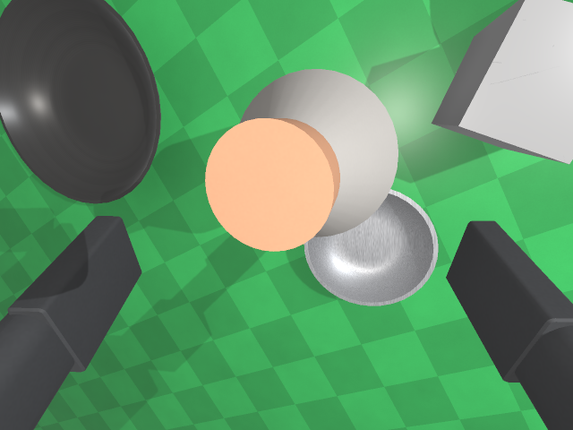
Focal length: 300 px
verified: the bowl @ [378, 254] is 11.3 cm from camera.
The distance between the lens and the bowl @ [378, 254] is 11.3 cm.
